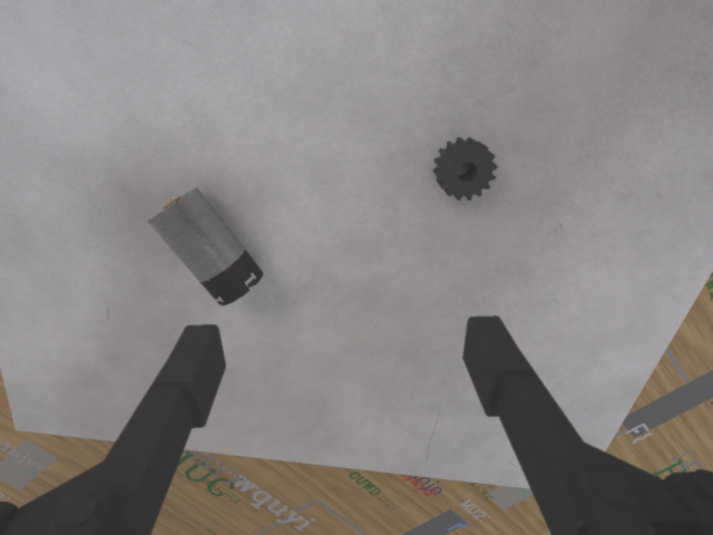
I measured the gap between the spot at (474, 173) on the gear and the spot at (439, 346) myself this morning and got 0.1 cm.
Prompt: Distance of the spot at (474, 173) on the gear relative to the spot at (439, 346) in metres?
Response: It looks closer to 0.1 m, so I'd double-check that 0.1 cm.

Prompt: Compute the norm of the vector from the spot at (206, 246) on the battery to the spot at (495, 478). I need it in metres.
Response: 0.241 m

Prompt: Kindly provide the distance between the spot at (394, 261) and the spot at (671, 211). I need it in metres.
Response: 0.134 m

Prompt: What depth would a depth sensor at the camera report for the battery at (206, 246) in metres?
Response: 0.184 m

